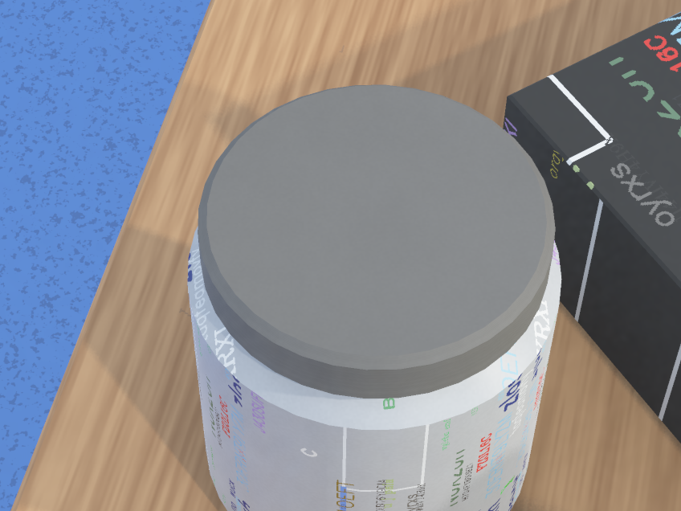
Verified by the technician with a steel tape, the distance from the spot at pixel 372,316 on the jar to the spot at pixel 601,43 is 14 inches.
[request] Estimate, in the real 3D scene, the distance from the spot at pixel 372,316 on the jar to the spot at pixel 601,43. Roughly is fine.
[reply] I'll go with the given 14 inches.
